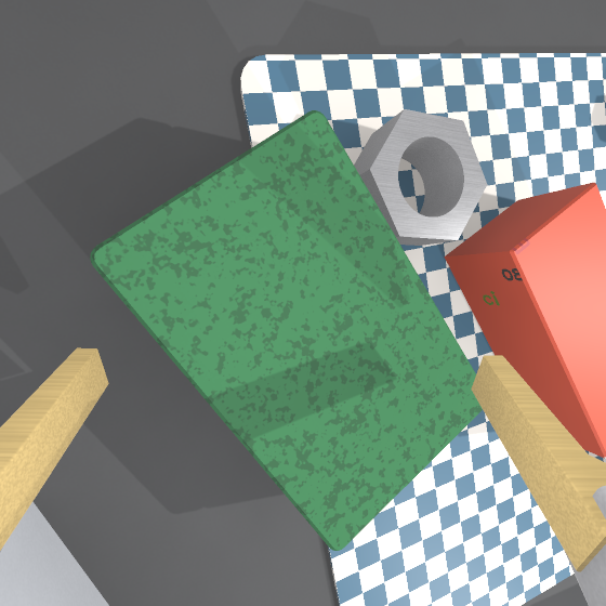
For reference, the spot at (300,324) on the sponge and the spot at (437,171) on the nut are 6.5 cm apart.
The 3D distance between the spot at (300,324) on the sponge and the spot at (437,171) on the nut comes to 6.5 cm.
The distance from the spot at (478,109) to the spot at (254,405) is 11.6 cm.
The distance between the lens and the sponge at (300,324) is 7.7 cm.
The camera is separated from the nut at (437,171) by 10.5 cm.
